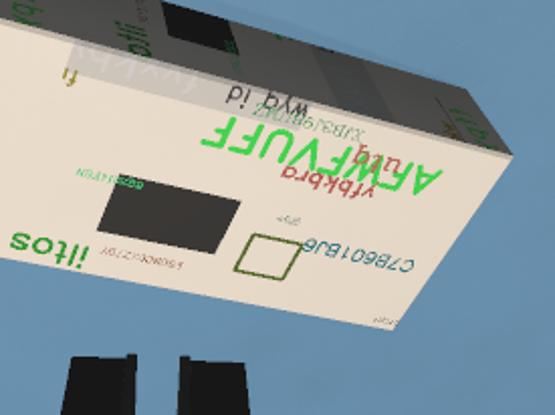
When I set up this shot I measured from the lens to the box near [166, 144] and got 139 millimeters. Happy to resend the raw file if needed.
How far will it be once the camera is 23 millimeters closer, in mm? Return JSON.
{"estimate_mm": 116}

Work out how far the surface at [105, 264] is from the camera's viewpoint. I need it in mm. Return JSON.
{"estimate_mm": 153}

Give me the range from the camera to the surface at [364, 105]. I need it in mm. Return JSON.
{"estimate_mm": 147}

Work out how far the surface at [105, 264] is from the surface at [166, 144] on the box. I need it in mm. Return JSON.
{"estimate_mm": 27}

